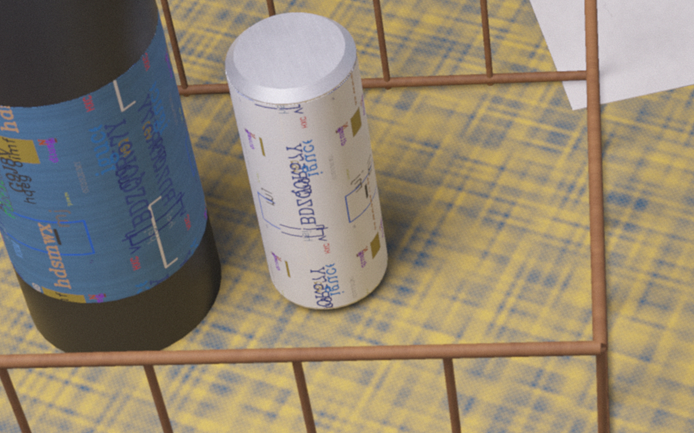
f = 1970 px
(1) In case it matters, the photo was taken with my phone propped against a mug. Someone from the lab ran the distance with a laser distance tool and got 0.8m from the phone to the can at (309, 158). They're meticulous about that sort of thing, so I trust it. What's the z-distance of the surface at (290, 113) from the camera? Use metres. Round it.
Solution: approx. 0.78m
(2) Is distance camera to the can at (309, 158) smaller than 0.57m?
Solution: no
